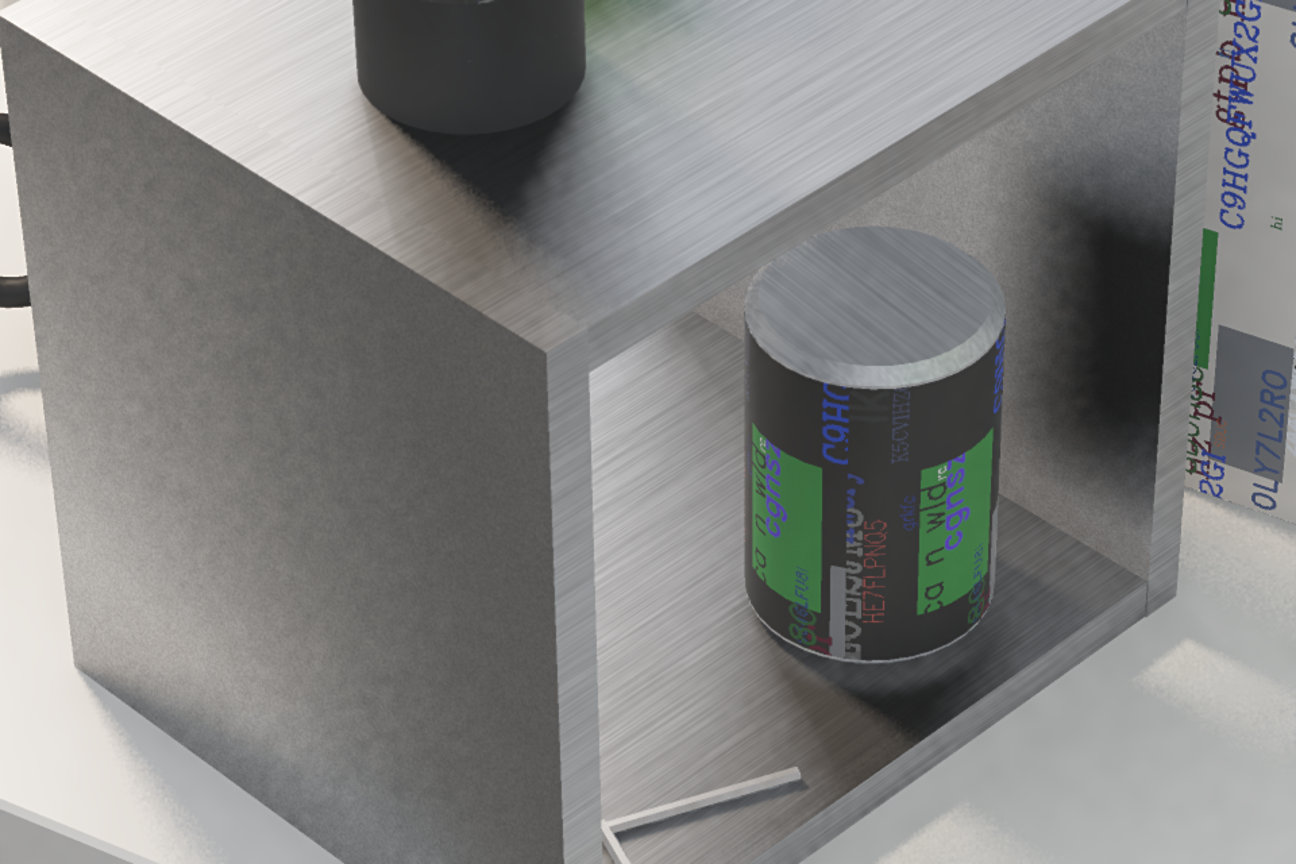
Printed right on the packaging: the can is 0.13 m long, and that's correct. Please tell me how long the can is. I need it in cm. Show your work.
Real span = 13.0 cm (given)
So the length is 13.0 cm.
